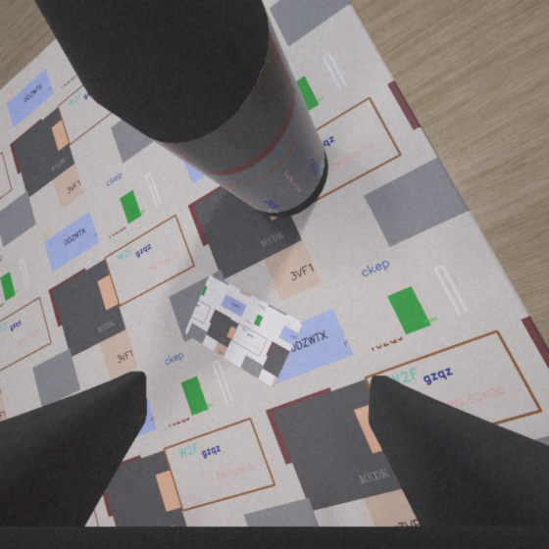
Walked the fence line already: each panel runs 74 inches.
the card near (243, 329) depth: 10 inches
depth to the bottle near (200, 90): 4 inches
